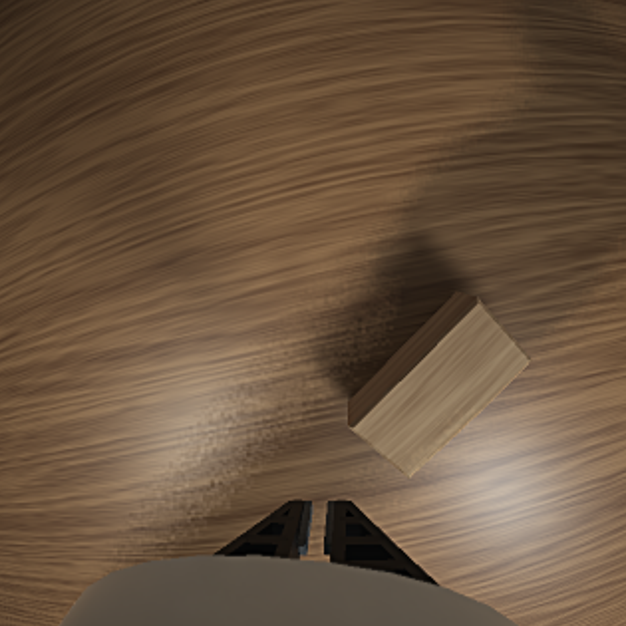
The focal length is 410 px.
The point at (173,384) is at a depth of 18.5 centimetres.
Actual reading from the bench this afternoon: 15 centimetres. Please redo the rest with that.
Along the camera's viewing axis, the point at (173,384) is 15 centimetres out.
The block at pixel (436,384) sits 11.6 centimetres from the camera.
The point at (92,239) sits 14.6 centimetres from the camera.
